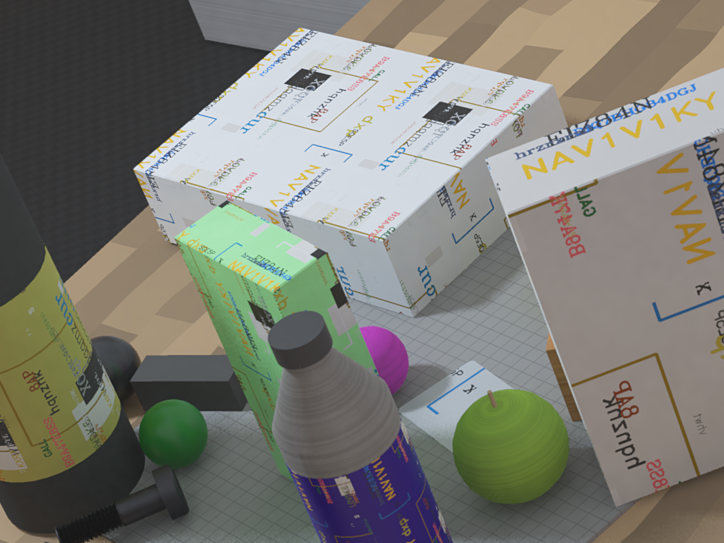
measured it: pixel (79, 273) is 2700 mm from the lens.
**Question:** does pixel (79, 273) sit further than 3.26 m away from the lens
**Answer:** no

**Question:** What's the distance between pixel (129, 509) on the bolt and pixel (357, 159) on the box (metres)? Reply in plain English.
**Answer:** 0.37 m

